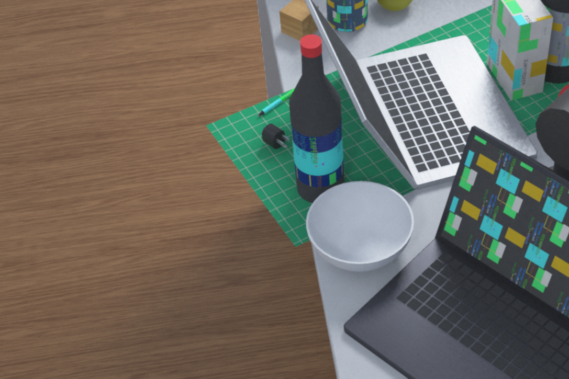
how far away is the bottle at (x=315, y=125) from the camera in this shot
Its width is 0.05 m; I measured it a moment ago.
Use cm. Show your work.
Real span ≈ 5.0 cm (given)
Endpoints: (290, 120), (341, 116)
Span in pixels = √((341 - 290)² + (120 - 116)²) = 51 px
Focal length ≈ 1110 px
Distance = focal length × real span / span in pixels = 1110 × 5.0 / 51 = 108.8 cm
